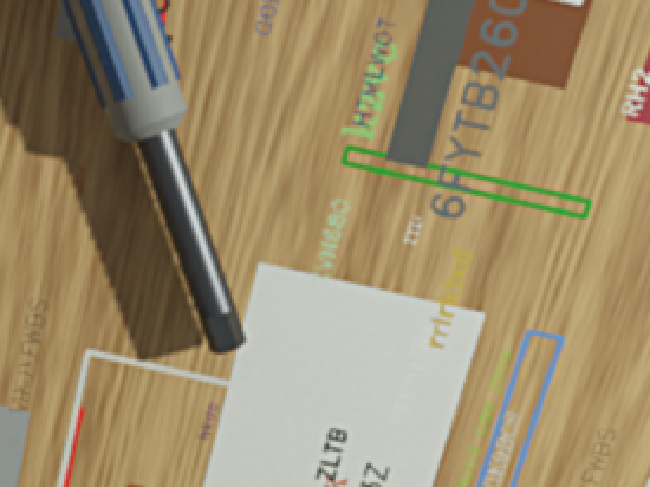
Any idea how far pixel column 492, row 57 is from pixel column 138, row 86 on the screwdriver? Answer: Just about 8.7cm.
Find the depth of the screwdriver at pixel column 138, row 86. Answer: Estimated at 25.3cm.
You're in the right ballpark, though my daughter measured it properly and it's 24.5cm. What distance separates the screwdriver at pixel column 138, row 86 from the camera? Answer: 24.5cm.
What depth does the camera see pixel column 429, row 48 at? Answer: The depth is 26.8cm.
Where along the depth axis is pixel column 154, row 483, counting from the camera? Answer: The depth is 27.9cm.
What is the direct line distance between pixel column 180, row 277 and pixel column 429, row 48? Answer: 8cm
